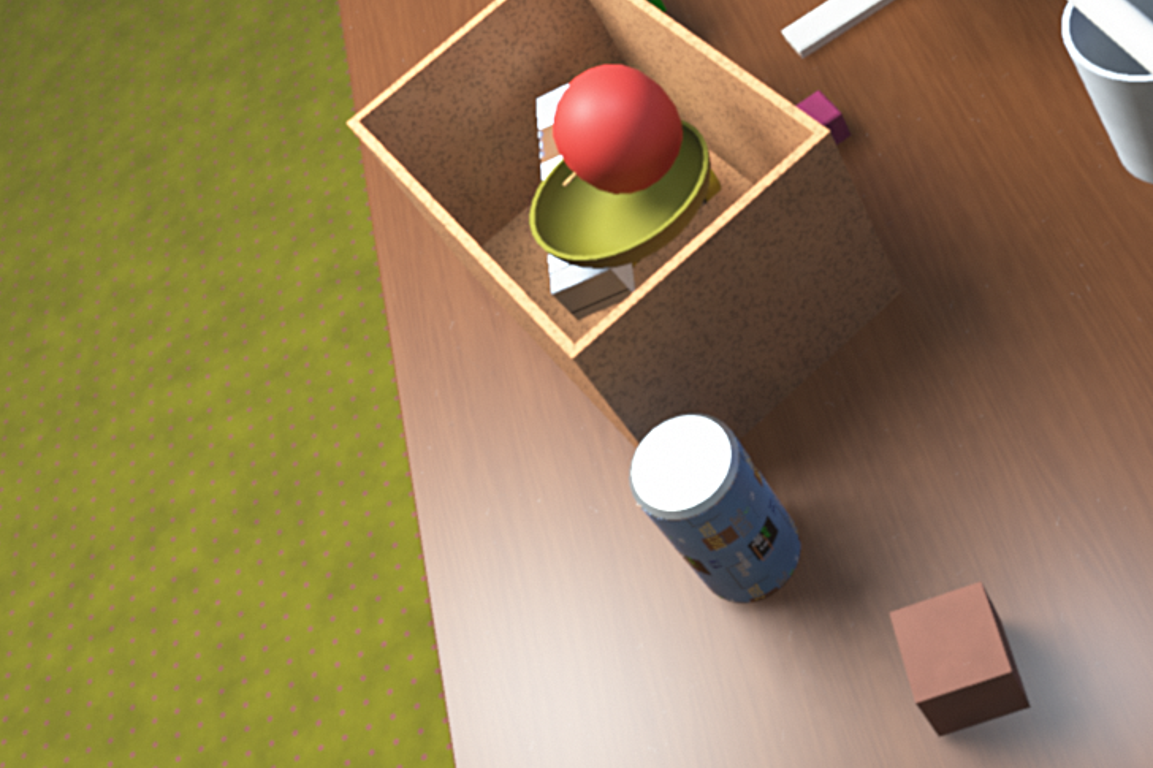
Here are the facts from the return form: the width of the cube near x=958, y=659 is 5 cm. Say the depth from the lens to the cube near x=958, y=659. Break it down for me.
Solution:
Real size = 5.0 cm (as stated)
Opposite edges: (908, 677), (1008, 643)
Size in the image = √((1008 − 908)² + (677 − 643)²) = 106 px
Focal length ≈ 1530 px
Depth = focal length × real size / size in the image = 1530 × 5.0 / 106 = 72.2 cm
